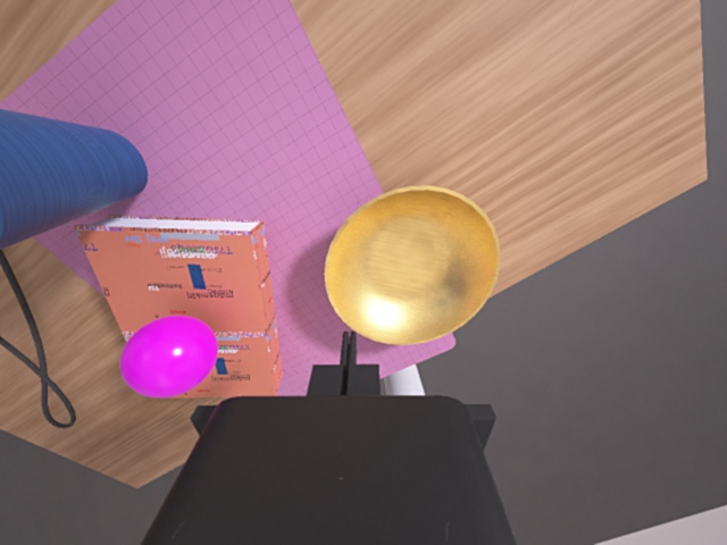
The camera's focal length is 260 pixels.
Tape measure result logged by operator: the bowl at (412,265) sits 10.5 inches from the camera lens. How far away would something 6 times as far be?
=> 63 inches
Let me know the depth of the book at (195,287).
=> 9.1 inches
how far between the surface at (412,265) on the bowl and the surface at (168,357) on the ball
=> 8.8 inches
